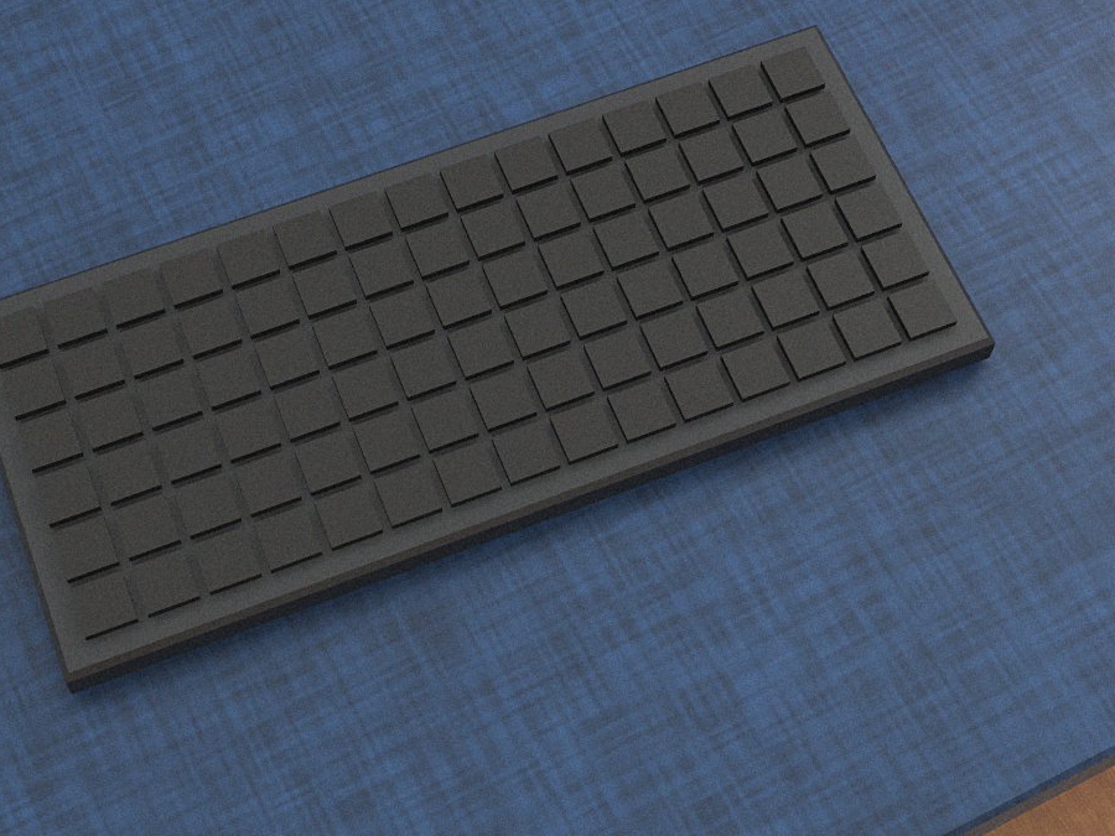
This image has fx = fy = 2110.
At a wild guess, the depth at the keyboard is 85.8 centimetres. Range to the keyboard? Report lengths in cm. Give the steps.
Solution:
Actual span ≈ 30.0 cm
Edge pixels: (10, 505), (913, 197)
Span in pixels = sqrt((913 - 10)^2 + (505 - 197)^2) = 954 px
Depth = focal length * actual span / span in pixels = 2110 * 30.0 / 954 = 66.4 cm
